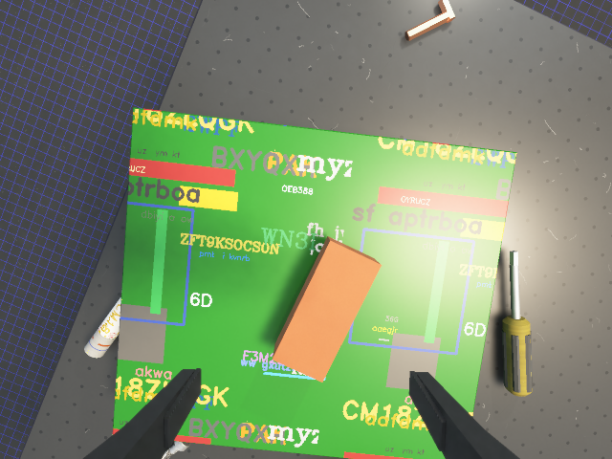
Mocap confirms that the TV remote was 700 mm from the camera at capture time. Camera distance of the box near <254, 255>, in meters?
0.213 m
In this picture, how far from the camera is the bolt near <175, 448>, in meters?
0.261 m
